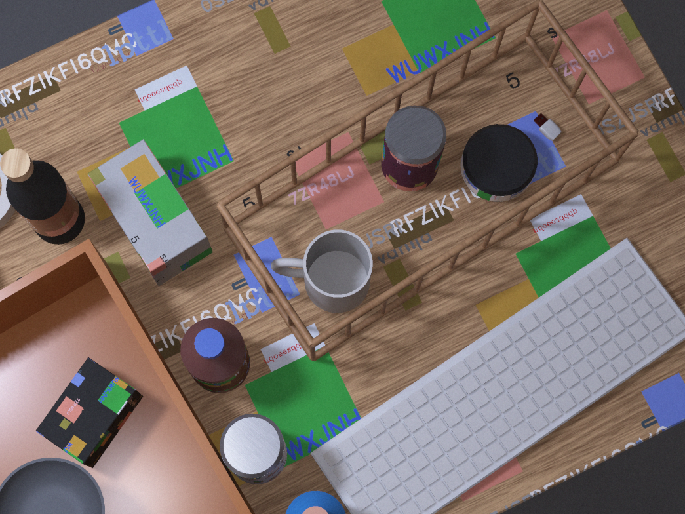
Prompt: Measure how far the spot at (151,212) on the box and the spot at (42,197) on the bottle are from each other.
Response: ~0.13 metres

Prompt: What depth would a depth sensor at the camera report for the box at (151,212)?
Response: ~1.53 metres

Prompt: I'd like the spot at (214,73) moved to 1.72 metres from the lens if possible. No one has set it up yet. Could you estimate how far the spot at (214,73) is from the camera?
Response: ~1.65 metres

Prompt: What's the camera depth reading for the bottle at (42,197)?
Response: ~1.45 metres

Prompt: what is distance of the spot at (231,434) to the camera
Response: ~1.43 metres

